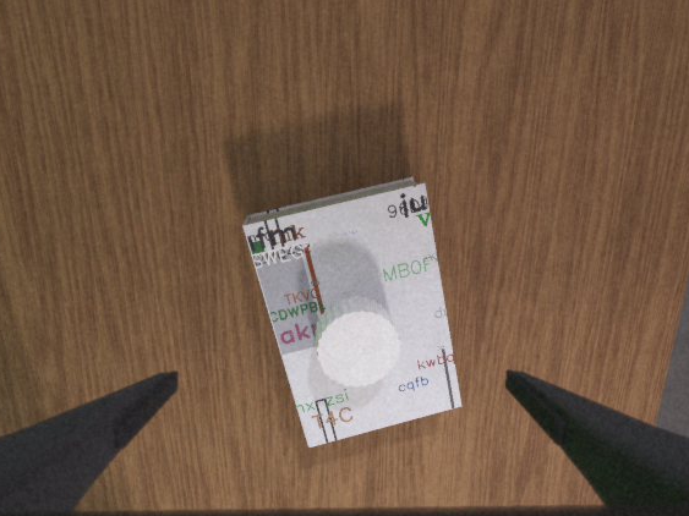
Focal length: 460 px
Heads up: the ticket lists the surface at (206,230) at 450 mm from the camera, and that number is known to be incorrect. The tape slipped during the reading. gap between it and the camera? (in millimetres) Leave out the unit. 333
